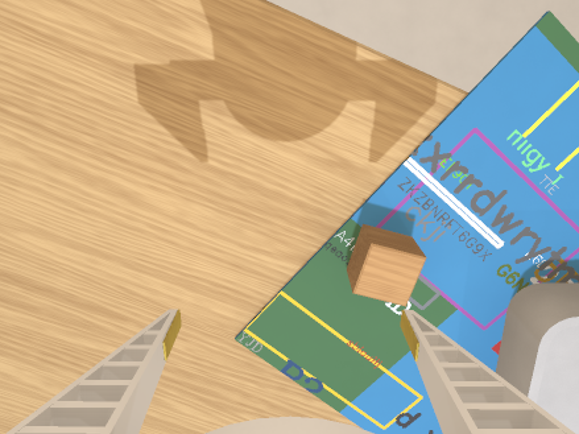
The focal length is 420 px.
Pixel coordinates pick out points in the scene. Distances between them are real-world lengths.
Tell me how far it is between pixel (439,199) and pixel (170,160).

16.5cm.

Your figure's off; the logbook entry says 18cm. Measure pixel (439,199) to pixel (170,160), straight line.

18cm.

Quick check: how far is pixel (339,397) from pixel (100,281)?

20.5cm.

